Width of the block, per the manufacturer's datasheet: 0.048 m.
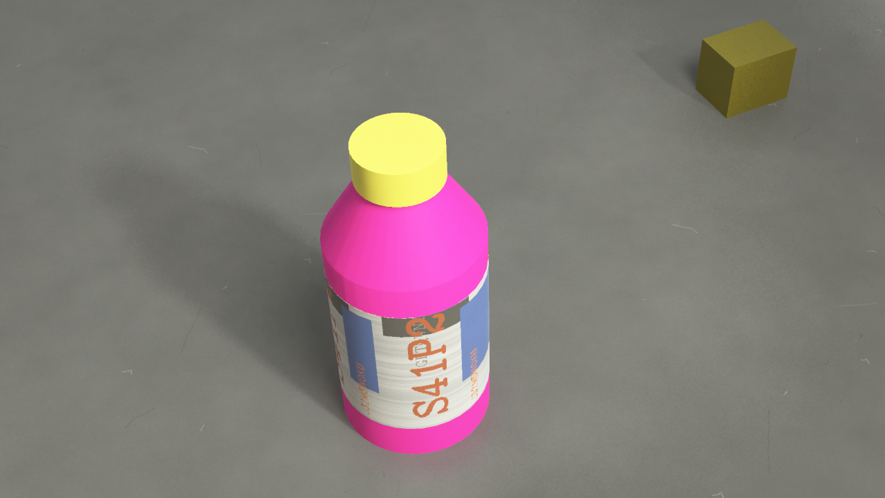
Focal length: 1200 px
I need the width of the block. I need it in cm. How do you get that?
Actual span ≈ 4.8 cm (from the question)
Answer: 4.8 cm
